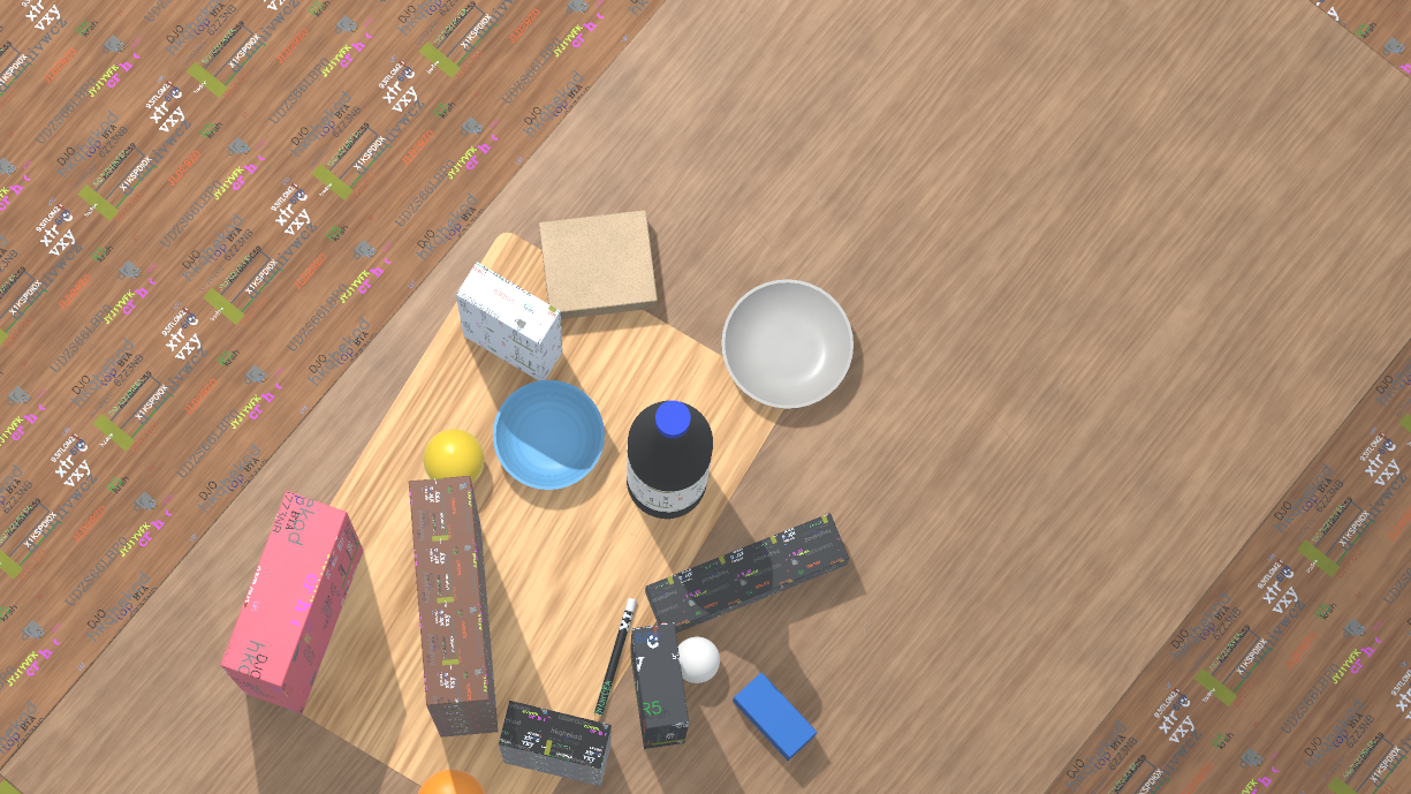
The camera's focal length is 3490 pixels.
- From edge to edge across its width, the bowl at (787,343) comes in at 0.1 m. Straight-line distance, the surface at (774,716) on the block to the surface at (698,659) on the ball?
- 0.07 m
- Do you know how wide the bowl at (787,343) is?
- 0.1 m
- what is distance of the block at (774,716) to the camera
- 2.61 m
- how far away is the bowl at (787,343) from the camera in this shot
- 2.69 m
